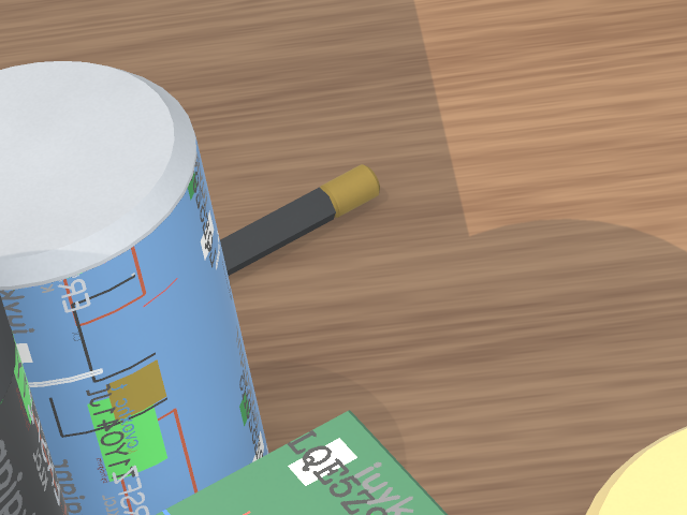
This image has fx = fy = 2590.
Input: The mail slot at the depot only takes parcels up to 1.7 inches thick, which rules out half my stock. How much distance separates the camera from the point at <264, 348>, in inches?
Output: 26.1
